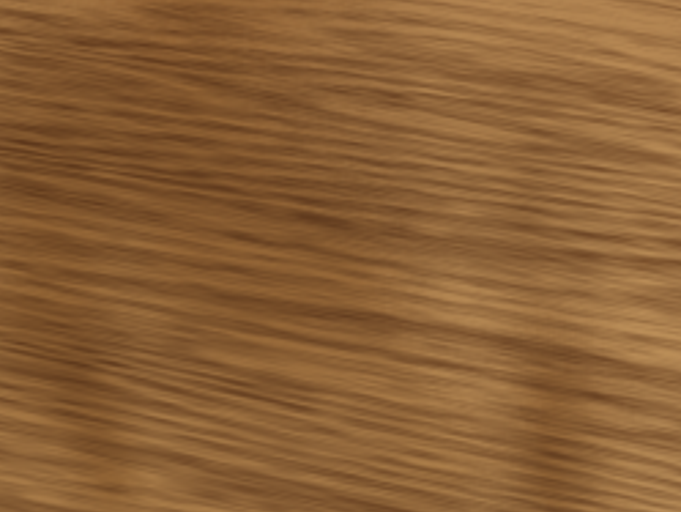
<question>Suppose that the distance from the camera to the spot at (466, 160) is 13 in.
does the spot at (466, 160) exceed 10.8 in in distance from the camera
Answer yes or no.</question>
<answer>yes</answer>
